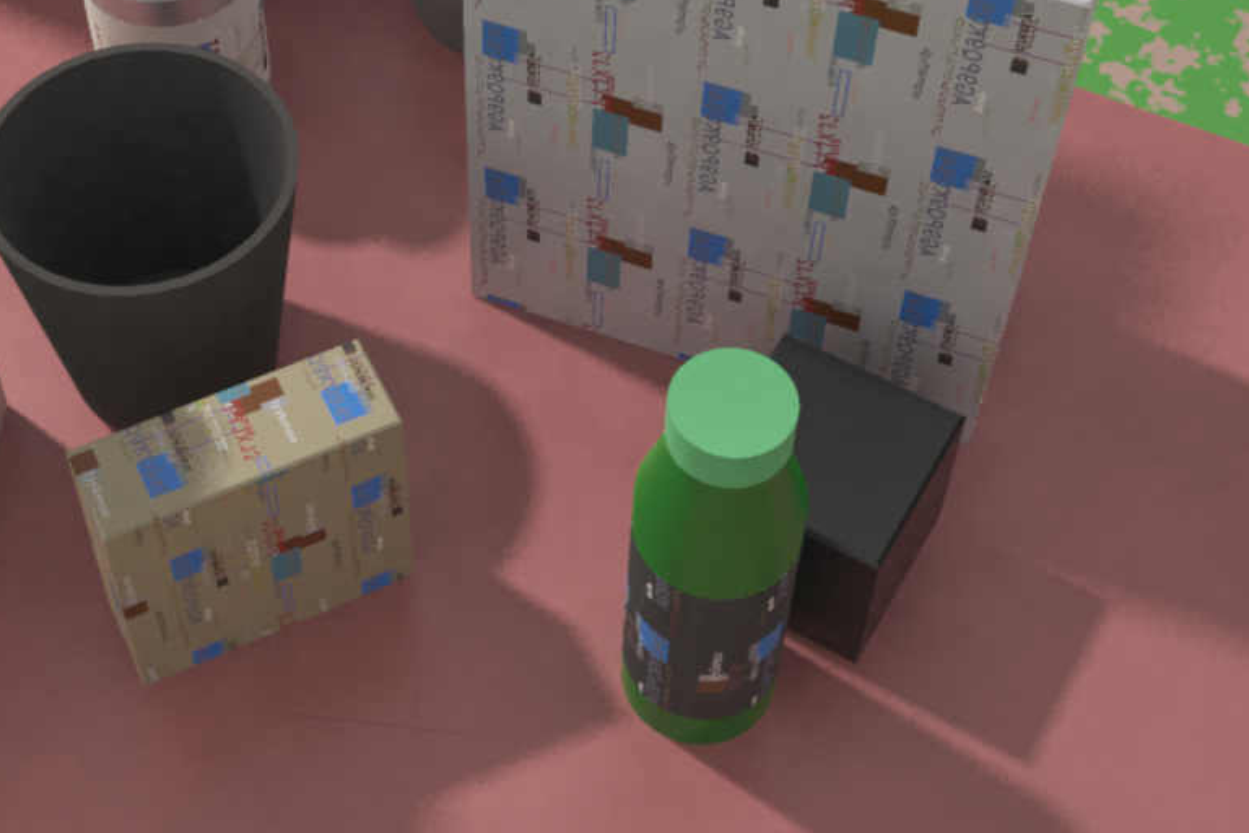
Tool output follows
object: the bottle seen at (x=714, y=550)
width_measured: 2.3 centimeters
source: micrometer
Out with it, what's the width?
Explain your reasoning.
Physical size = 2.3 cm, as given
No estimate is needed, so the answer is 2.3 cm.
